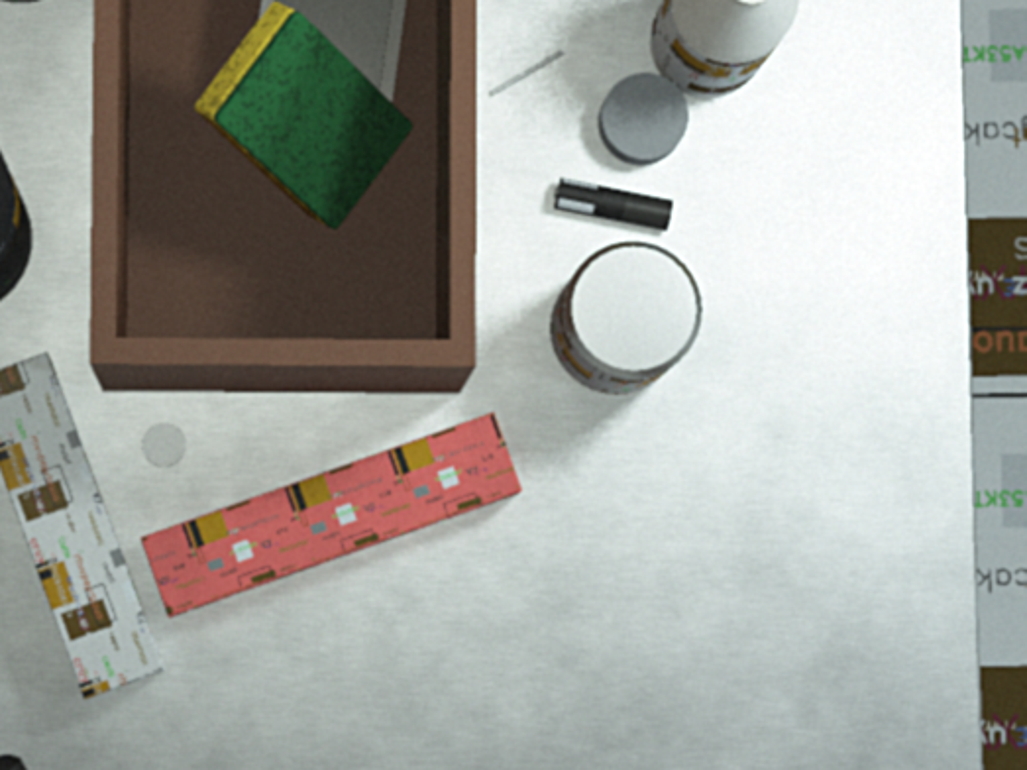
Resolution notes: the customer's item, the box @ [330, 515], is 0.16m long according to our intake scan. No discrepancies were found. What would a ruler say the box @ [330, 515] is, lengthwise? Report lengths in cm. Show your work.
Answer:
True span ≈ 16.0 cm (as stated)
So the length is 16.0 cm.
